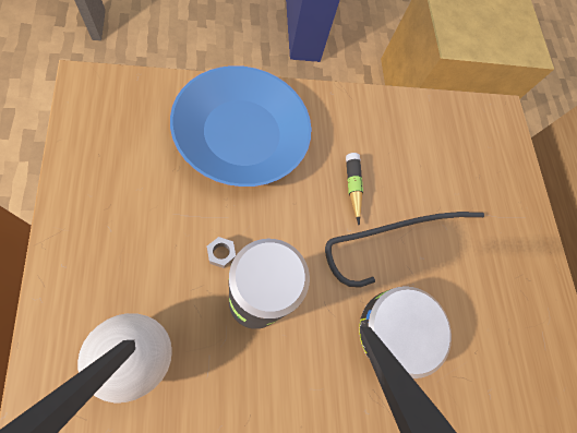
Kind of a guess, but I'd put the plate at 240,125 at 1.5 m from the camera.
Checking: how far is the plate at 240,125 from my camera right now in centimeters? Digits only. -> 41.9
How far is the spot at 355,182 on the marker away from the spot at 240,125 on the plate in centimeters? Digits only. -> 14.5
